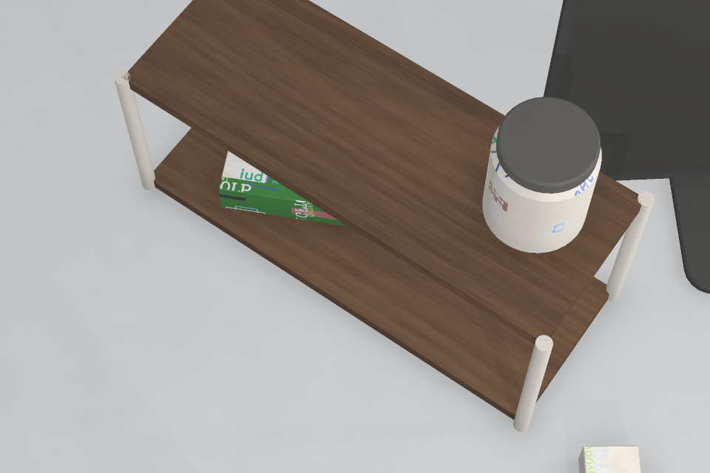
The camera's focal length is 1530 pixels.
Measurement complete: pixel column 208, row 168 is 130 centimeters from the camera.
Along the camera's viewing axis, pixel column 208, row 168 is 130 centimeters out.
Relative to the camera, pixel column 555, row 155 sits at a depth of 100.8 centimeters.
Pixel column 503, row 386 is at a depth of 121.1 centimeters.
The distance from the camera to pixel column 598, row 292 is 124.8 centimeters.
